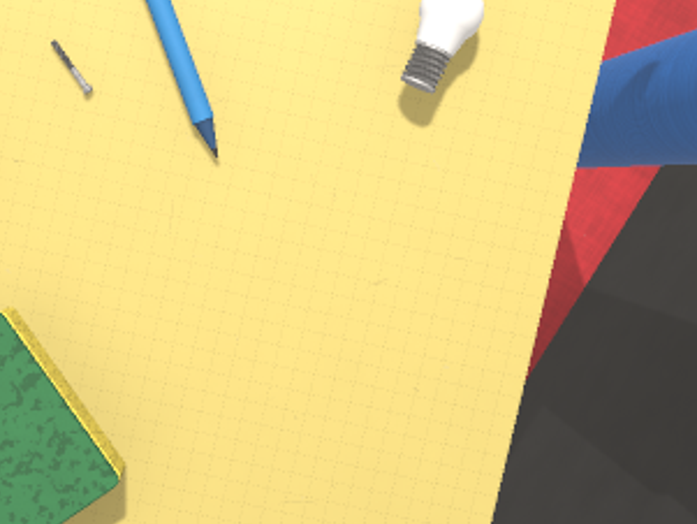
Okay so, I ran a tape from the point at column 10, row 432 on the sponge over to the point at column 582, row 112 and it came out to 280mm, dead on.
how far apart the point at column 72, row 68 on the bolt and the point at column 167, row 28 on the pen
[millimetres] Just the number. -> 45
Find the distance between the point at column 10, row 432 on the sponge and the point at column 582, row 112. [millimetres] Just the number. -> 280
